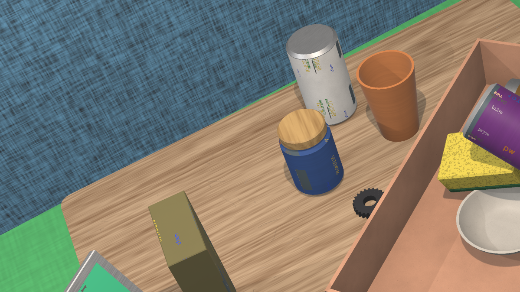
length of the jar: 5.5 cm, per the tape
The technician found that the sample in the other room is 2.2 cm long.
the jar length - 5.5 cm
